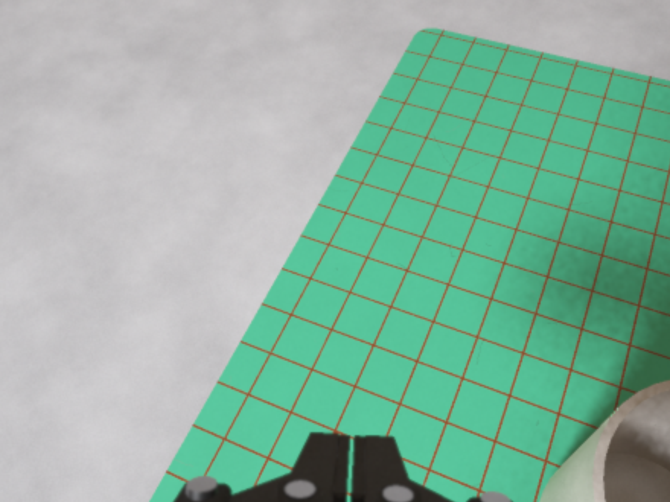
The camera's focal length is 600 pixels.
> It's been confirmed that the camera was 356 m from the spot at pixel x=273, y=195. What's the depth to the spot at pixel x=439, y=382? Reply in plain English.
282 mm from the camera.
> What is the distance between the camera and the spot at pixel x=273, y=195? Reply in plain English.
About 356 mm, going by the photo. Is 356 m a typo?
